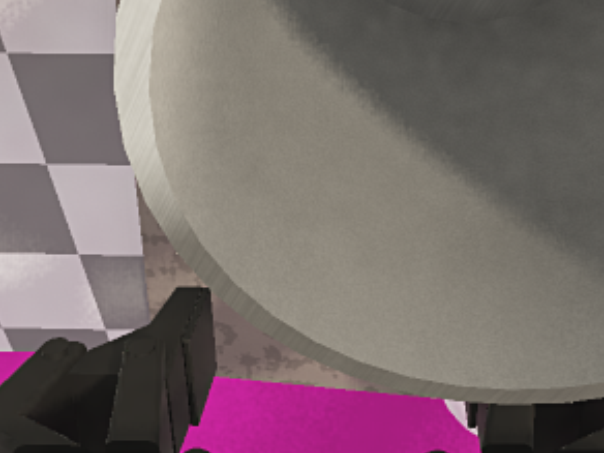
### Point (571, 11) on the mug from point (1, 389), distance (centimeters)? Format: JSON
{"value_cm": 12.8}

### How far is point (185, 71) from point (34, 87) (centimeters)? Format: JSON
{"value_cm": 13.5}

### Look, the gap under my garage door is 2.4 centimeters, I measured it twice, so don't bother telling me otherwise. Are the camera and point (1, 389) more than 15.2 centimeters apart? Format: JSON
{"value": false}

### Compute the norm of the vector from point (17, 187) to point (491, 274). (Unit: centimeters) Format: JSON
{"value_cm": 16.2}

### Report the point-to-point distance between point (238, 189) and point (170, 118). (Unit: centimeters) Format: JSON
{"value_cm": 1.7}

